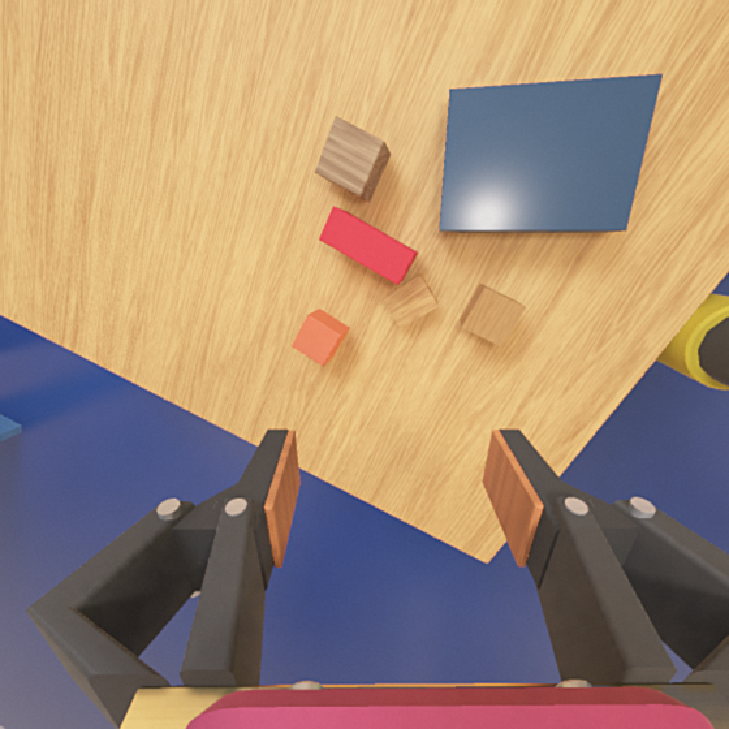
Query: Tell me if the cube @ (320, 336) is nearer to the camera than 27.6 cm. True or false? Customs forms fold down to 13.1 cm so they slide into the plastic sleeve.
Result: False
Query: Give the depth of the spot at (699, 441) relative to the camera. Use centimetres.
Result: 104 cm
